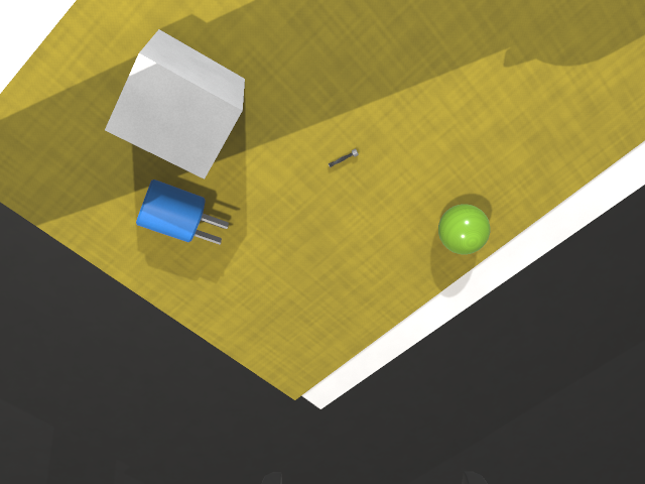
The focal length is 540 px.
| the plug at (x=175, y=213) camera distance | 13 inches |
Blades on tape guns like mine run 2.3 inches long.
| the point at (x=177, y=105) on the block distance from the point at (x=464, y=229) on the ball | 8 inches |
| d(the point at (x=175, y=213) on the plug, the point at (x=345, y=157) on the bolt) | 4 inches |
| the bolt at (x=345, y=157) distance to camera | 14 inches |
